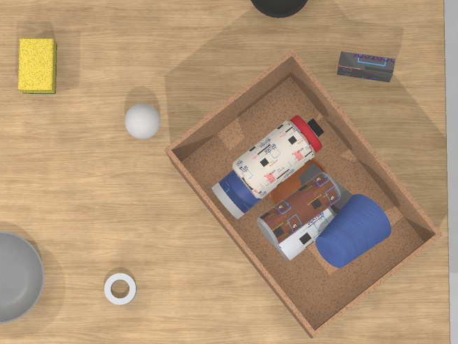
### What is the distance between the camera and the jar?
It's roughly 7.1 feet from the lens.

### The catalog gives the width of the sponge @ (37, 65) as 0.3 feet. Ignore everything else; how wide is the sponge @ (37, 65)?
0.3 feet wide.

